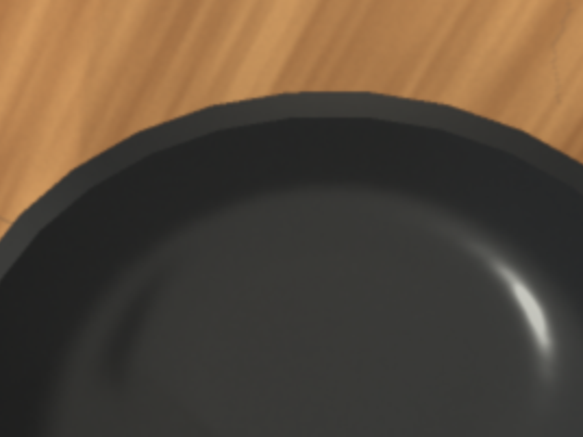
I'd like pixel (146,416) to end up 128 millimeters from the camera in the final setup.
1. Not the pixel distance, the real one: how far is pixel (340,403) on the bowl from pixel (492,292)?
Straight line: 28 millimeters.
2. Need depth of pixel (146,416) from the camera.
Close to 175 millimeters.
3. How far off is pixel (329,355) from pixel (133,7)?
roughly 56 millimeters
